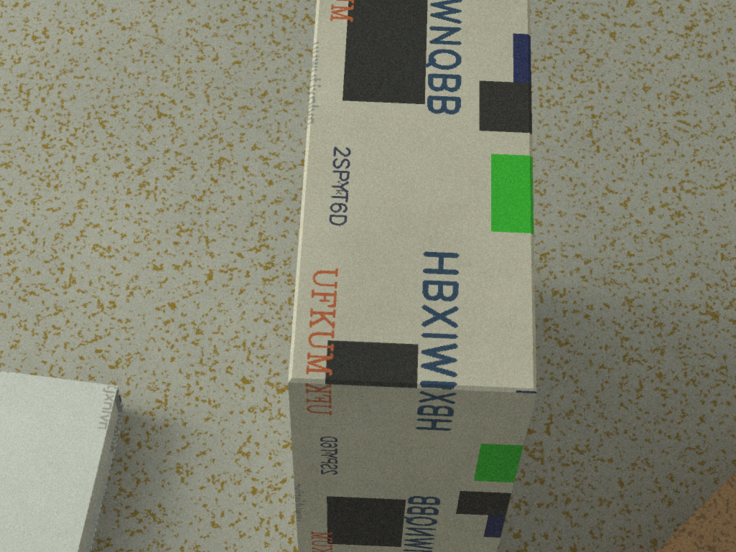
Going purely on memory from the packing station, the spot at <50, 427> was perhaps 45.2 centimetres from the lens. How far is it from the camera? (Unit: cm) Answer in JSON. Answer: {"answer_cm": 63.5}
